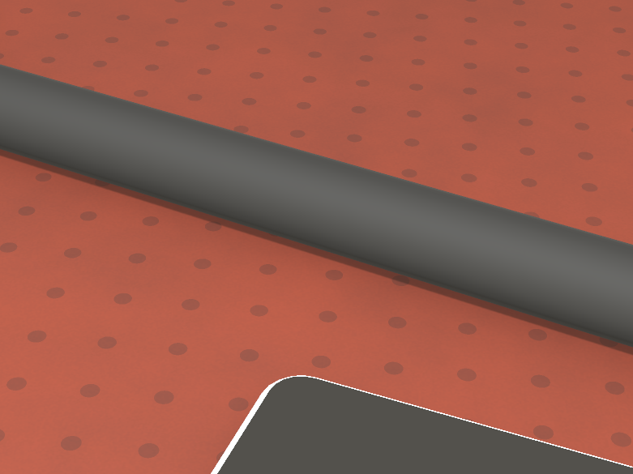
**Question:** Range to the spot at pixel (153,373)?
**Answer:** About 330 millimeters.

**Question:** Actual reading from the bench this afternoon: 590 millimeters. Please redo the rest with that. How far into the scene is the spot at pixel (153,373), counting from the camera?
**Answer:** It's 590 millimeters away.

